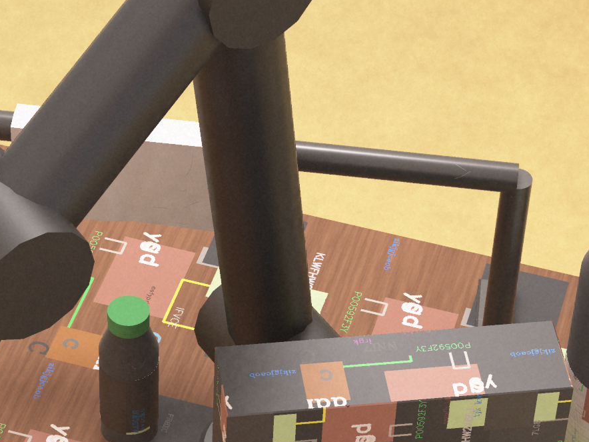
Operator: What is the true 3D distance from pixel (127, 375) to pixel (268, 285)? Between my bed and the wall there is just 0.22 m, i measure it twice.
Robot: 0.19 m.
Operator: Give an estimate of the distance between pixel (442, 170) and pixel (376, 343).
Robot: 0.29 m.
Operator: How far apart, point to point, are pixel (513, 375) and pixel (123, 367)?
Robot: 0.38 m.
